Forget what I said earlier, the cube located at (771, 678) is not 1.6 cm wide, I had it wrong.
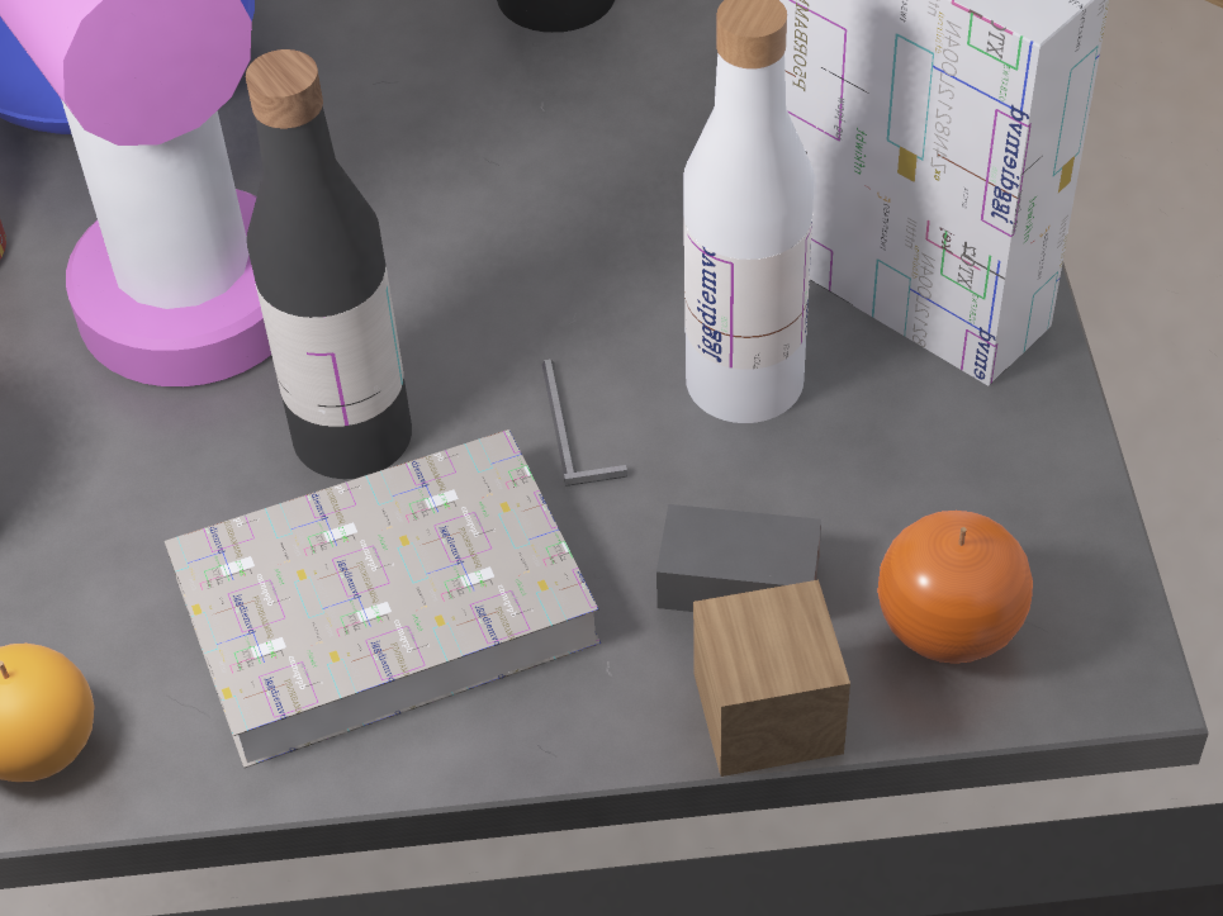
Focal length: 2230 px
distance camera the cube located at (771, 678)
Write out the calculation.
Actual size ~ 6.7 cm
Edges: (698, 690), (843, 664)
Size in the image = sqrt((843 - 698)**2 + (690 - 664)**2) = 147 px
Distance from the camera = focal length * actual size / size in the image = 2230 * 6.7 / 147 = 101.6 cm
